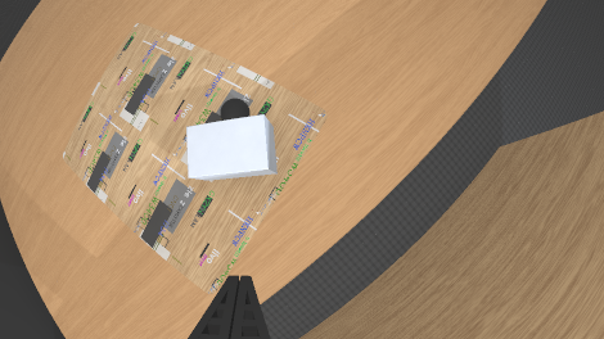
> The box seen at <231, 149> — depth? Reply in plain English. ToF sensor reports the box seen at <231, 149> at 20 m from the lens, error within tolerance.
20 m can't be right. It looks like about 0.342 m.
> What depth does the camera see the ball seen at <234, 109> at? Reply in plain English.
It's roughly 0.371 m from the lens.
